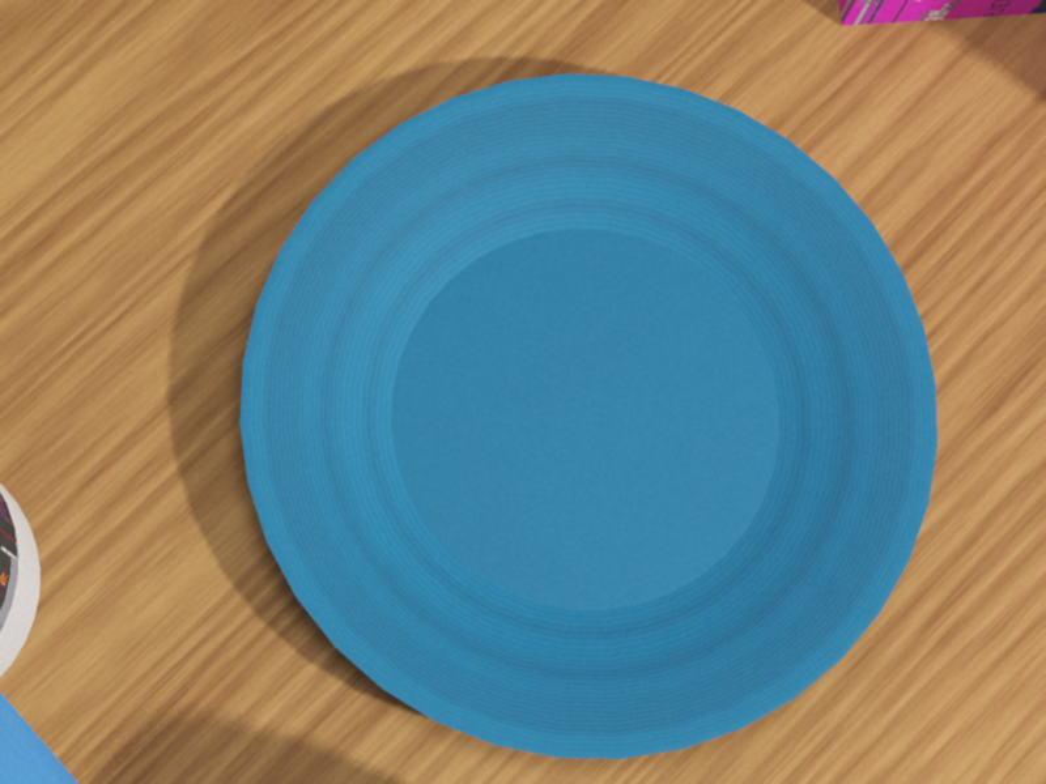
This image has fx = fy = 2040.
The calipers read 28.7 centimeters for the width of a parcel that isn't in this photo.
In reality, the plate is 21.9 centimeters wide.
